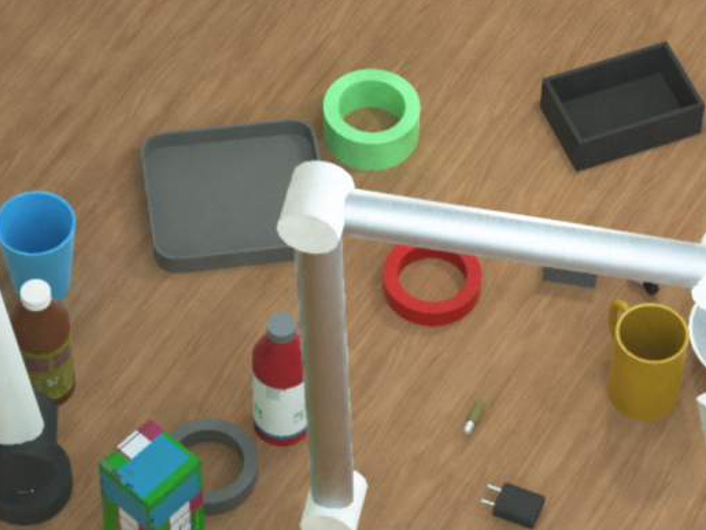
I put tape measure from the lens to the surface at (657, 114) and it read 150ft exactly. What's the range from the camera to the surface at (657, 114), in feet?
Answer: It looks closer to 11.4ft, so I'd double-check that 150ft.
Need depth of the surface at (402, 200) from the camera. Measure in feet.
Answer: I'd estimate 8.5ft.
